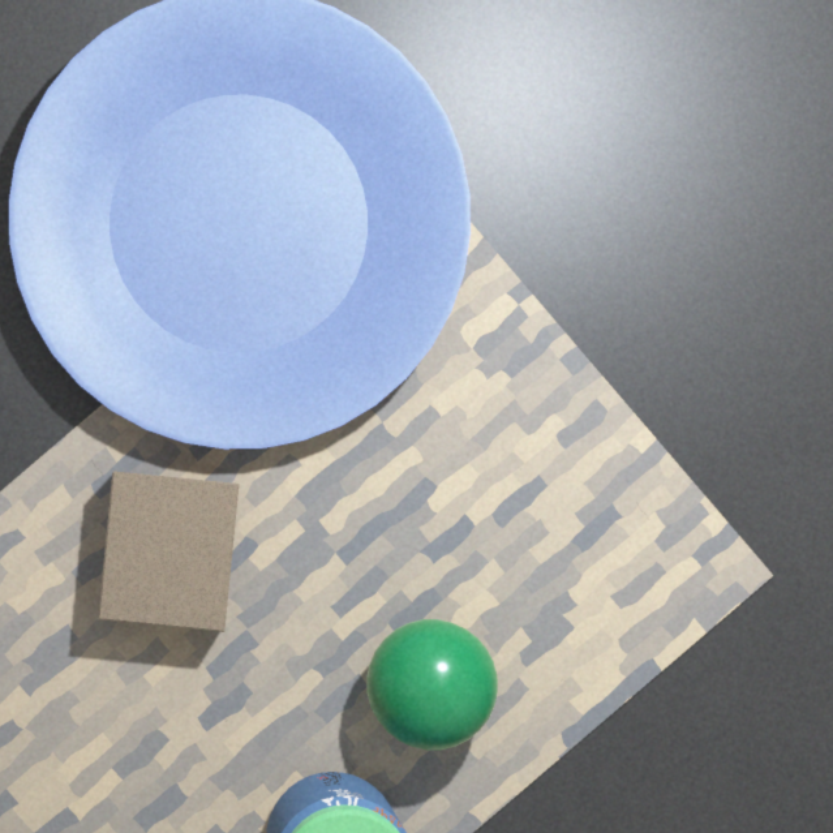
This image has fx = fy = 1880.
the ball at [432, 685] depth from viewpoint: 82.4 centimeters
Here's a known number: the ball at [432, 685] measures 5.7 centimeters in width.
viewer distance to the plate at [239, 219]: 87.3 centimeters
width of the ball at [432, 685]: 5.7 centimeters
